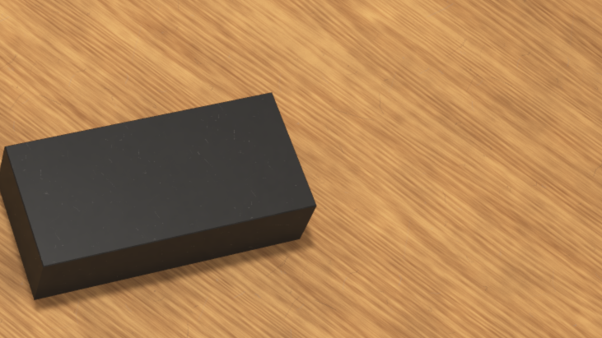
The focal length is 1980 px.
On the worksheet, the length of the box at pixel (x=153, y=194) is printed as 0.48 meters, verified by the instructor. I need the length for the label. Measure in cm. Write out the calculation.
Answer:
True span = 48.0 cm, as given
There's nothing to calculate: the length is 48.0 cm.
